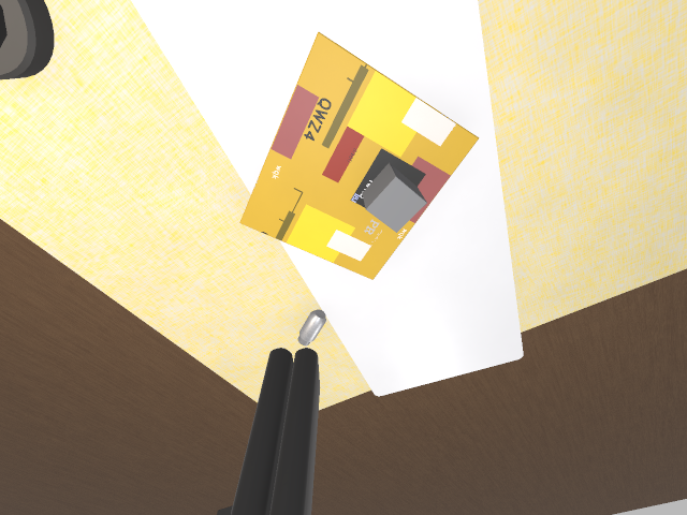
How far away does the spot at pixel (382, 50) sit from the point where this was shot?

Approximately 246 mm.

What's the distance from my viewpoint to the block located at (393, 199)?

The depth is 251 mm.

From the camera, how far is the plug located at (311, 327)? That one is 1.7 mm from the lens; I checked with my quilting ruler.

It looks closer to 384 mm, so I'd double-check that 1.7 mm.

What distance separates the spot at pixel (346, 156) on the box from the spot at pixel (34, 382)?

It's about 2223 mm.

